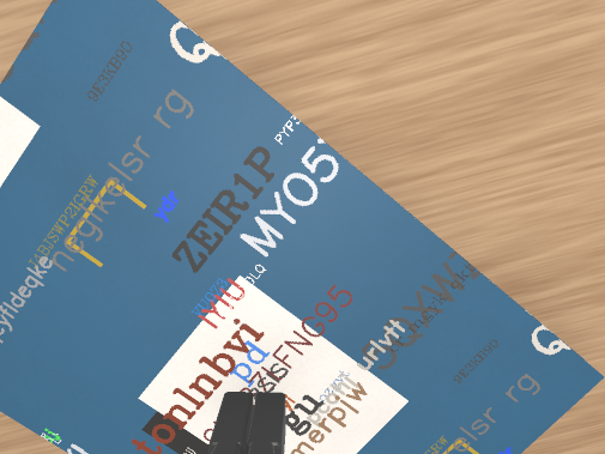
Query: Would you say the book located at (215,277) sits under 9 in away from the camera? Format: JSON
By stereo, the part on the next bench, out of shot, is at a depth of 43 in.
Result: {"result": true}
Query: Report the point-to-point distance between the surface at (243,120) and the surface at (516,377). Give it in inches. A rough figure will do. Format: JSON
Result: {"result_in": 5}
